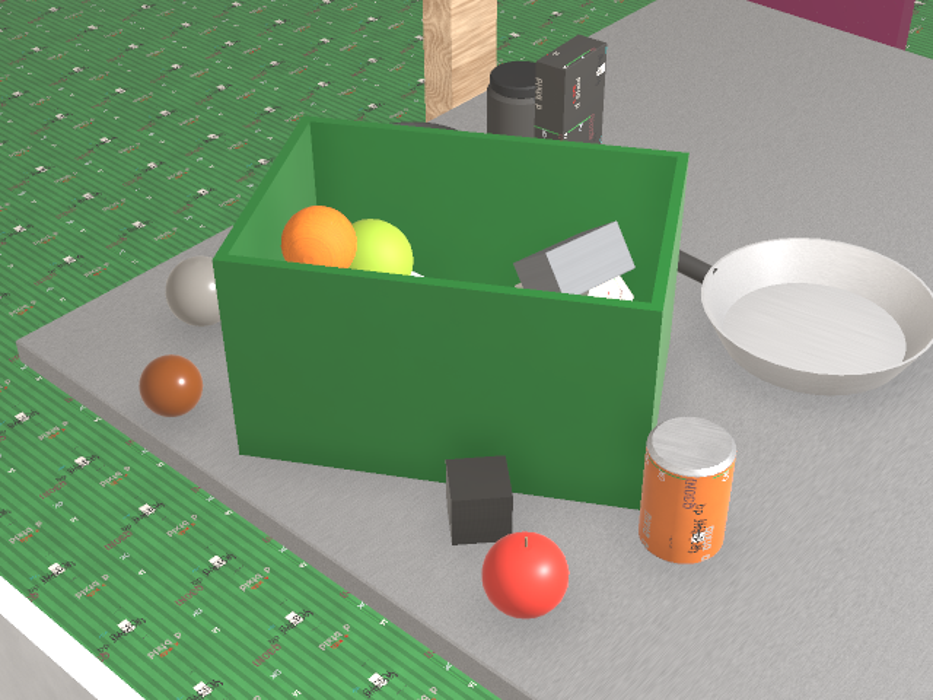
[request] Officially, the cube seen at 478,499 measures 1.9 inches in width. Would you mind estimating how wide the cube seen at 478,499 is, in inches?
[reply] 1.9 inches
